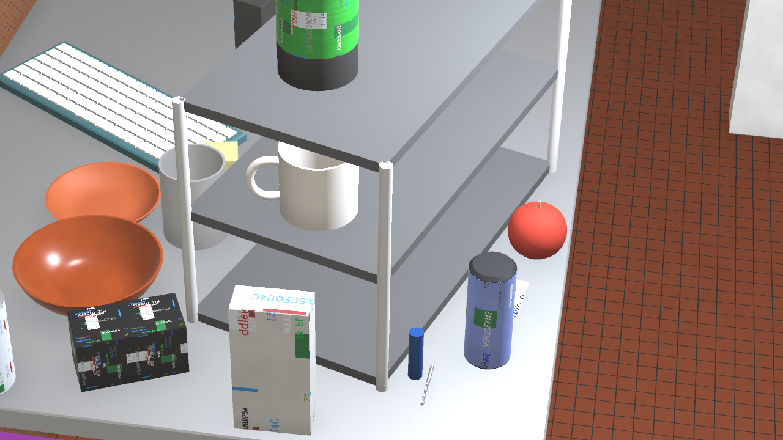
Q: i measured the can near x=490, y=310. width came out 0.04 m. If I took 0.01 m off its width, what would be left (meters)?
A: 0.03 m
